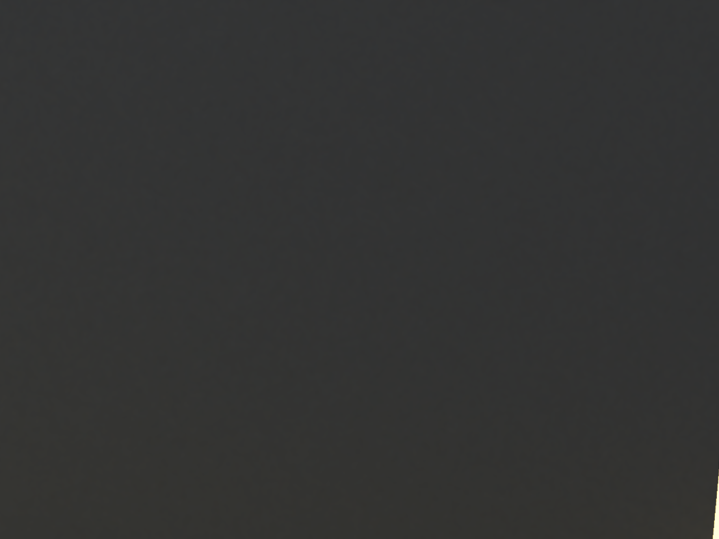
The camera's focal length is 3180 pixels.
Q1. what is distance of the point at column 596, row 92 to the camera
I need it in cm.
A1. About 111.1 centimetres

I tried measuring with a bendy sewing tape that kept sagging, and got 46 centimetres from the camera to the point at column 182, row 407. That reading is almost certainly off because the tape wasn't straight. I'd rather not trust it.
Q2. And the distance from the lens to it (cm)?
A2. About 116.2 centimetres

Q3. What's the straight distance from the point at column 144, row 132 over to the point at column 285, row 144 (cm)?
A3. About 5 centimetres

